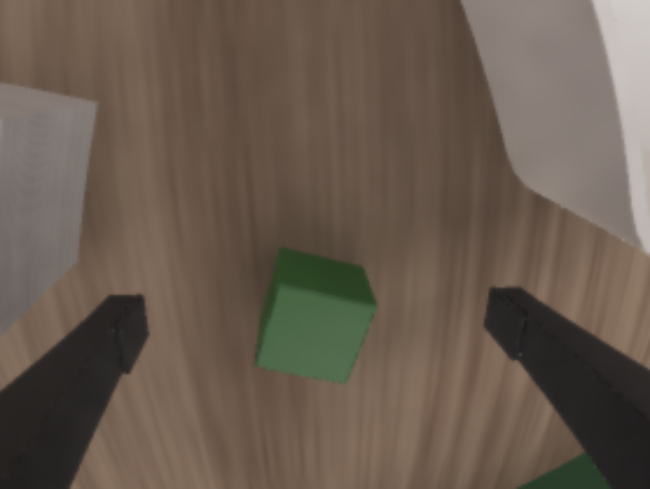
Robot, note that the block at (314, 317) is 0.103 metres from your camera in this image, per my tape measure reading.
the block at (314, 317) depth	0.103 metres
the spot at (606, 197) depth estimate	0.075 metres
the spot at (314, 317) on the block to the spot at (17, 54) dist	0.108 metres
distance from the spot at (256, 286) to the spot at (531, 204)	0.084 metres
